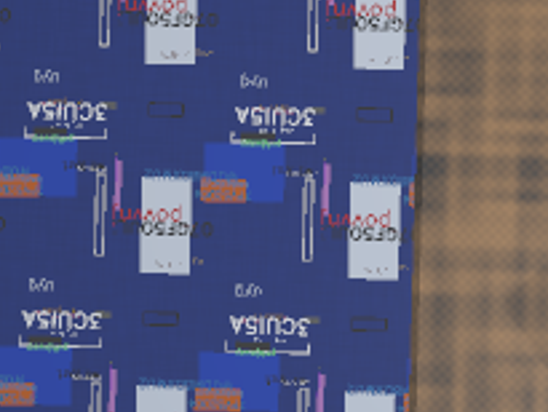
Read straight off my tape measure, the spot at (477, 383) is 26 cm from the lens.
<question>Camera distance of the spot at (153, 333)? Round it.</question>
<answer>115 cm</answer>
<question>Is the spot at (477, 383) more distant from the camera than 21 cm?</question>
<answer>yes</answer>
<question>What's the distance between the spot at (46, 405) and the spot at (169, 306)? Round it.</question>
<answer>17 cm</answer>
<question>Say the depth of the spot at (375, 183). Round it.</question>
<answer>111 cm</answer>
